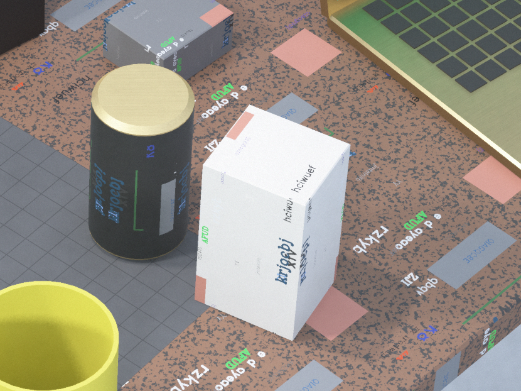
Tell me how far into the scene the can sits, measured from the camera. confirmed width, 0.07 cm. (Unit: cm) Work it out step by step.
0.07 cm can't be right, so I'll go by the picture.
Physical span ≈ 6.5 cm
Edge pixels: (90, 160), (191, 163)
Apparent span = √((191 - 90)² + (163 - 160)²) = 101 px
Focal length ≈ 2930 px
Distance from the camera = focal length · physical span / apparent span = 2930 · 6.5 / 101 = 188.6 cm
